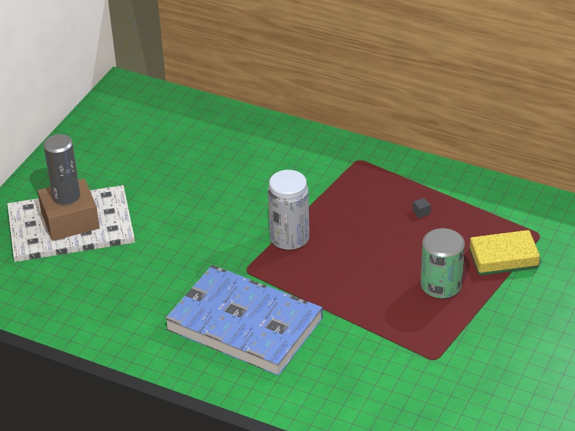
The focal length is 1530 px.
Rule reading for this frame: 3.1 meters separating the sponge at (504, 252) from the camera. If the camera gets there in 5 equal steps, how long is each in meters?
0.62
